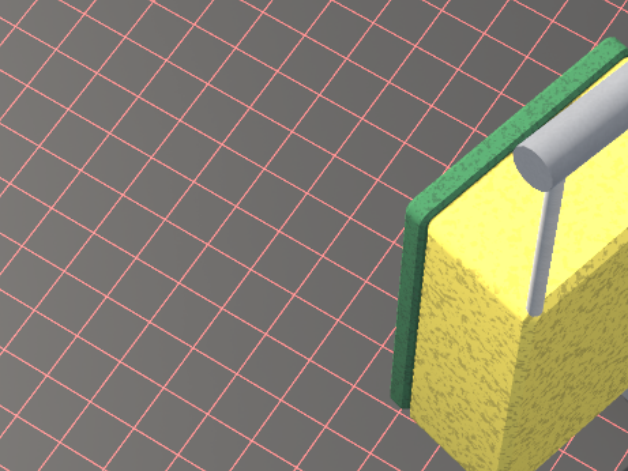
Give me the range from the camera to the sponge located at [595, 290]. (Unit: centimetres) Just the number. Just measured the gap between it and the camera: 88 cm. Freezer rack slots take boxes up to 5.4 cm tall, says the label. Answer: 88
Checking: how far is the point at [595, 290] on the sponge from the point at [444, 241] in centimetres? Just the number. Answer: 4.9
